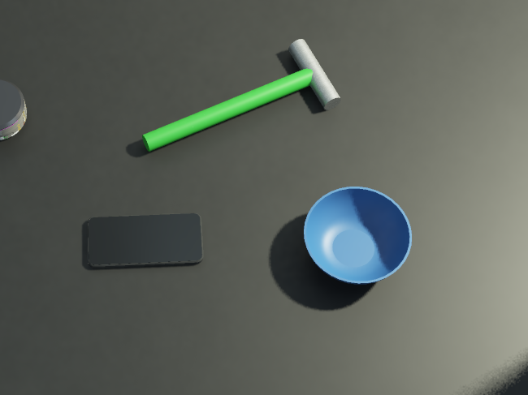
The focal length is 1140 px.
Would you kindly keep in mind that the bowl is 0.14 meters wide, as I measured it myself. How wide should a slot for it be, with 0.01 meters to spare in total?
0.15 meters
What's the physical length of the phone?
0.15 meters
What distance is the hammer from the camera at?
1.58 meters
